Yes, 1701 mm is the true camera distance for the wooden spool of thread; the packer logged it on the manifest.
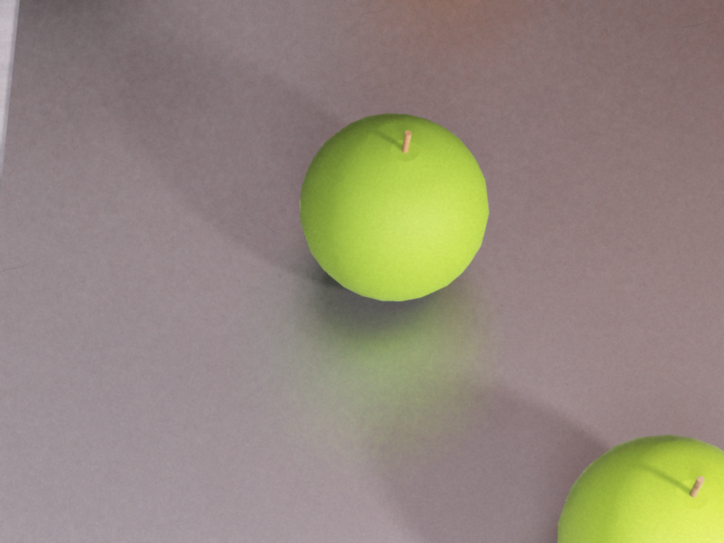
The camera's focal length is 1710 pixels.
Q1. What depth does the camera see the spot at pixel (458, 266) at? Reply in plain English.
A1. In camera coordinates, the spot at pixel (458, 266) has a depth of 668 mm.

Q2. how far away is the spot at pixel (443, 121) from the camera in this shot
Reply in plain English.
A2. The distance from the camera to the spot at pixel (443, 121) is 759 mm.

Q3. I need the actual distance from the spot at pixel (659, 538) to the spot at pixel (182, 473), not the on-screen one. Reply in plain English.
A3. The distance from the spot at pixel (659, 538) to the spot at pixel (182, 473) is 181 mm.

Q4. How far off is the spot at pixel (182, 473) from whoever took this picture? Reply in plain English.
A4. The camera depth at the spot at pixel (182, 473) is 640 mm.

